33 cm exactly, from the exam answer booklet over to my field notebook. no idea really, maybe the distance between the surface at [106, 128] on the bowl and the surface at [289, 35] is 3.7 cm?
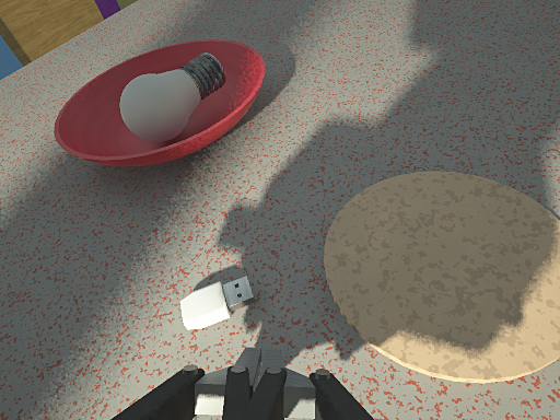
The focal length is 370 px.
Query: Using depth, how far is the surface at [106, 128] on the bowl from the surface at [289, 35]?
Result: 18.7 cm
